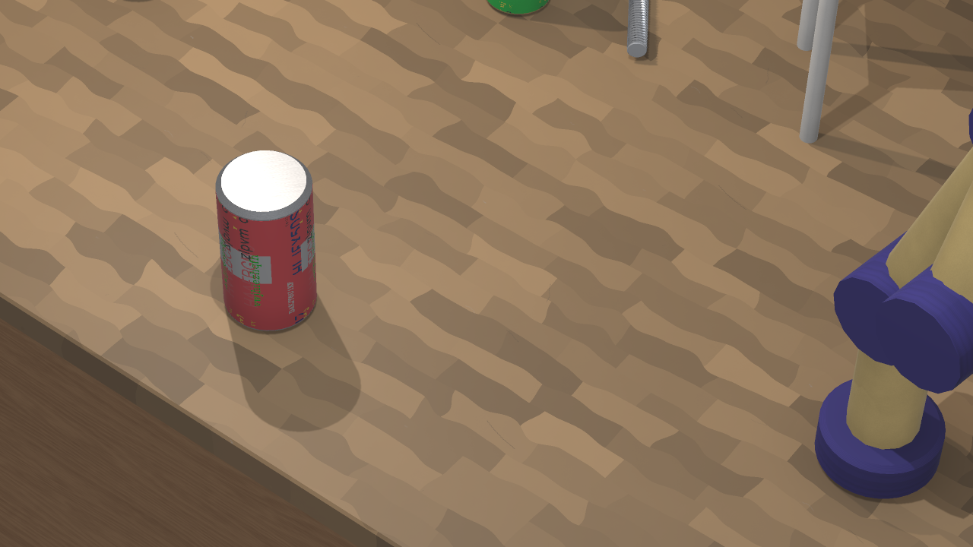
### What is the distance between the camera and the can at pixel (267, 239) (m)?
1.87 m

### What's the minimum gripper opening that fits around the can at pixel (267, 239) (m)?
0.06 m

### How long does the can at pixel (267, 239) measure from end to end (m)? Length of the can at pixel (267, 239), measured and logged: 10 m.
I think there's been a mix-up: it looks like 0.13 m, not 10 m.

